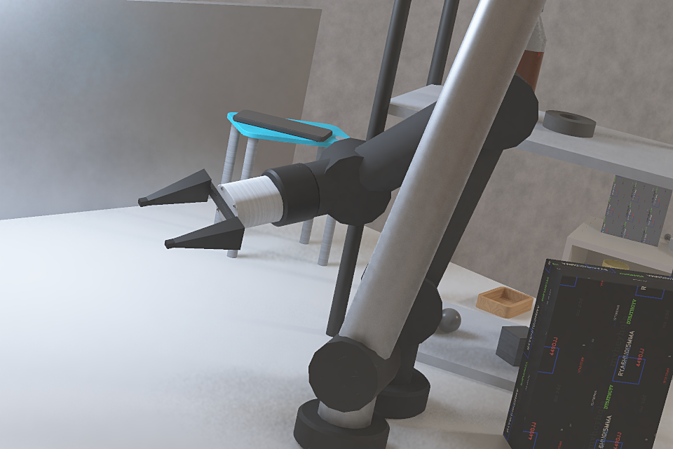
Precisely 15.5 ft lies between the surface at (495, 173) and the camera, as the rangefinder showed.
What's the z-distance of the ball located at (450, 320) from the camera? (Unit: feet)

6.6

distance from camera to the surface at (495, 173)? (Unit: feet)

15.5

